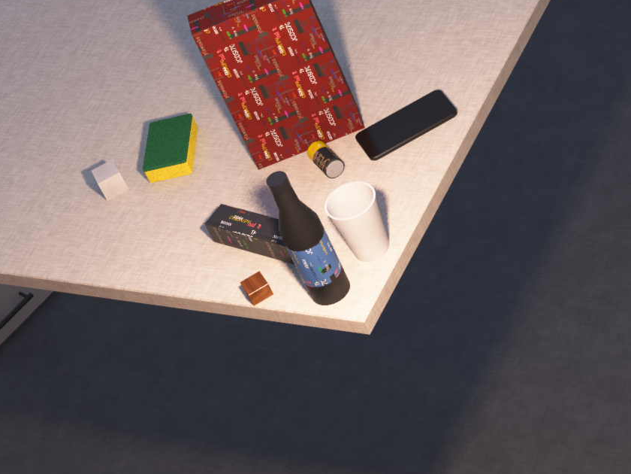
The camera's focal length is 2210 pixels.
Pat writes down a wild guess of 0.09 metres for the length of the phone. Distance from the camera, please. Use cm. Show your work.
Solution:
Real size ≈ 15.3 cm
Opposite edges: (362, 149), (449, 100)
Size in pixels = √((449 − 362)² + (149 − 100)²) = 100 px
Depth = focal length × real size / size in pixels = 2210 × 15.3 / 100 = 338.1 cm
